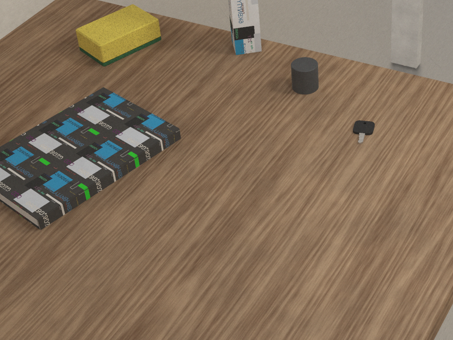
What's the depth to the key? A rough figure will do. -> 129 cm.
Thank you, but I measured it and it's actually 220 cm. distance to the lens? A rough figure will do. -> 220 cm.
